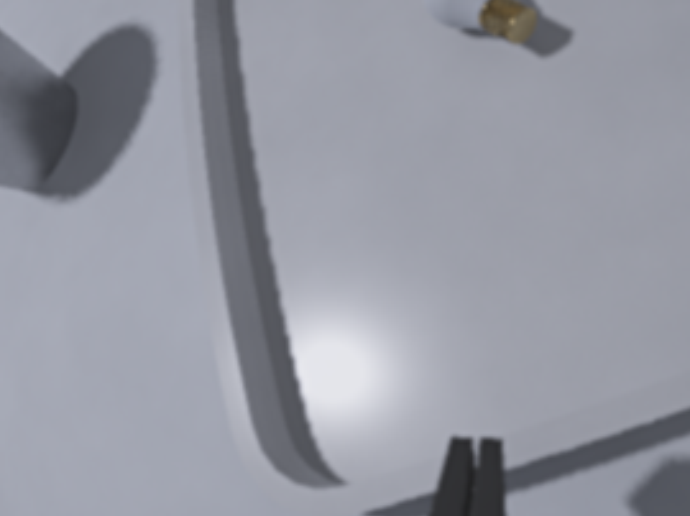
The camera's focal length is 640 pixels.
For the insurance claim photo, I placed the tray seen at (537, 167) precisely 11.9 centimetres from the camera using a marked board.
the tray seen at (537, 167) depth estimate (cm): 11.9
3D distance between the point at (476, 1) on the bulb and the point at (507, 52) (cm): 1.4
